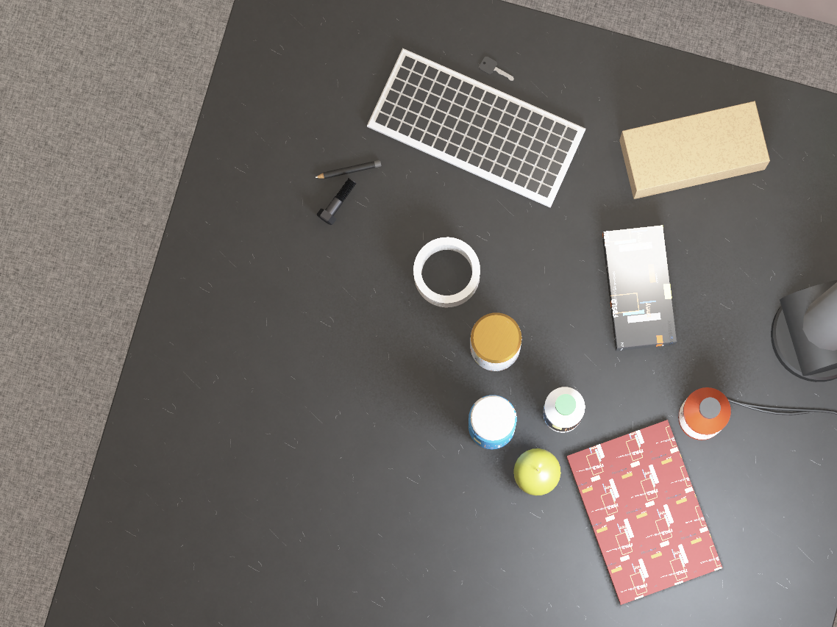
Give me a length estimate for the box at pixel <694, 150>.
about 0.21 meters

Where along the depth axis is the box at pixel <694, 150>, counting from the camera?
about 3.92 meters

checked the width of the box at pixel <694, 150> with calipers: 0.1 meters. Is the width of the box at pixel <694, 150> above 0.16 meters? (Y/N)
N

